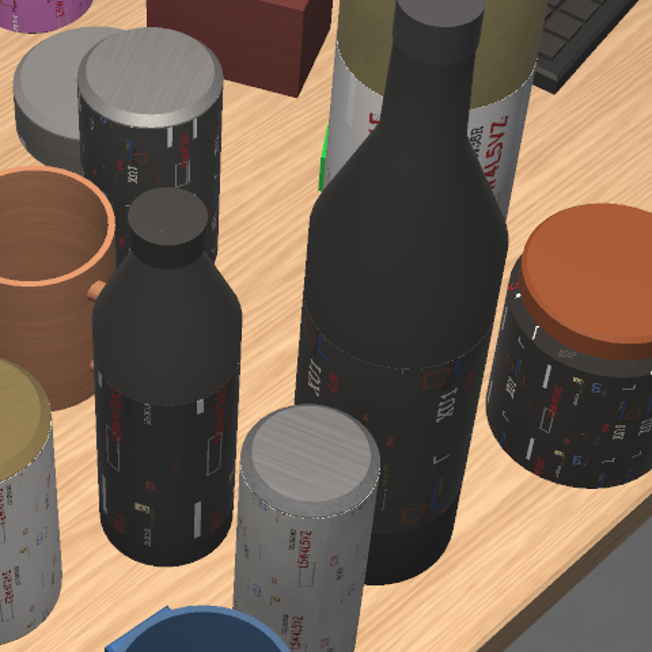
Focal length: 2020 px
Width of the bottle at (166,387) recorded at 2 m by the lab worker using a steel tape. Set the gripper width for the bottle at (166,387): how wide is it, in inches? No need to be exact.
I think there's been a mix-up: it looks like 2 inches, not 2 m.
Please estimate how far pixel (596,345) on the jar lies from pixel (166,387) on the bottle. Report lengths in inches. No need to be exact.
Looks like 7 inches.
